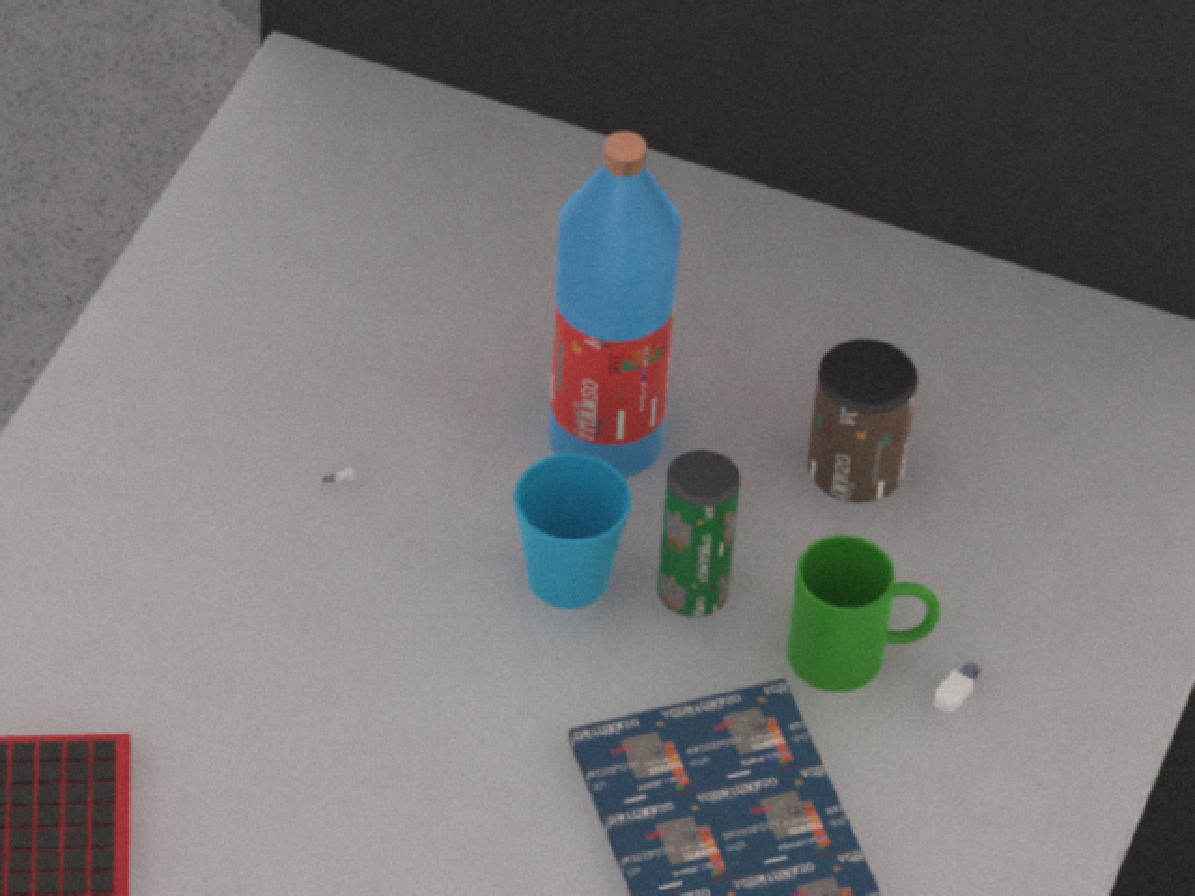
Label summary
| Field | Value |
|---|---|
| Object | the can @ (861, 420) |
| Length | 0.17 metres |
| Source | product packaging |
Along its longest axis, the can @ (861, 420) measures 0.17 metres.
